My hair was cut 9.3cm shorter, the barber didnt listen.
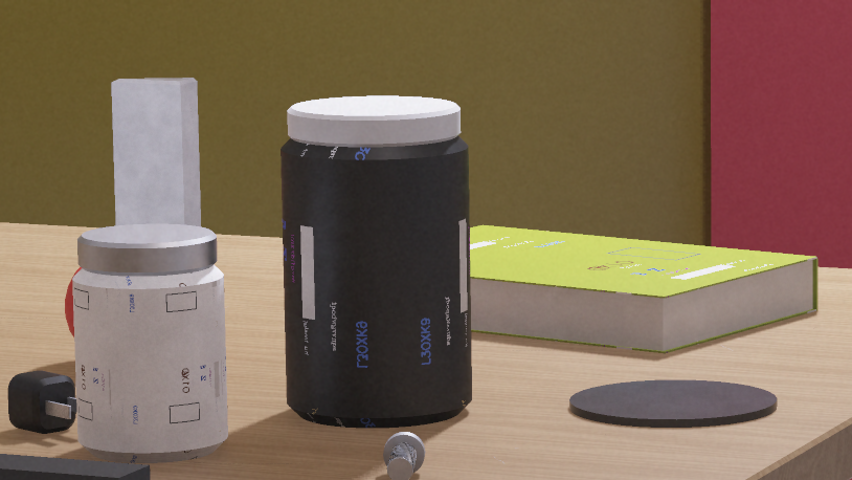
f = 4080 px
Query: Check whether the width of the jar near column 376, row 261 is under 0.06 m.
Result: no
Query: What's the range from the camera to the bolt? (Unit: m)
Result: 1.8
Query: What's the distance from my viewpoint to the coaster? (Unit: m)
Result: 1.97
